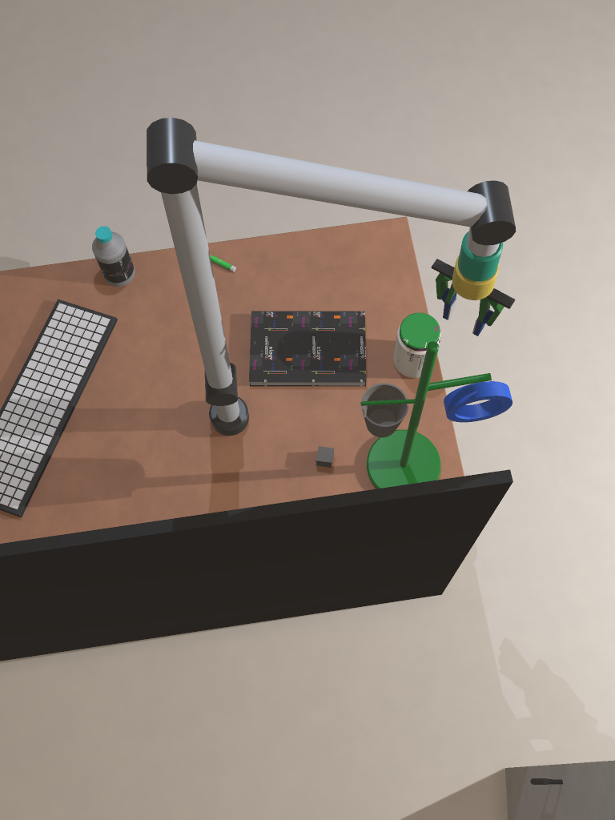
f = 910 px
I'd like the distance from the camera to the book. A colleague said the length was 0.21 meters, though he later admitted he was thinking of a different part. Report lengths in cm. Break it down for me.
Real size ≈ 22.5 cm
Endpoints: (250, 348), (365, 348)
Size in the image = 365 − 250 = 115 px
Depth = focal length × real size / size in the image = 910 × 22.5 / 115 = 178.0 cm
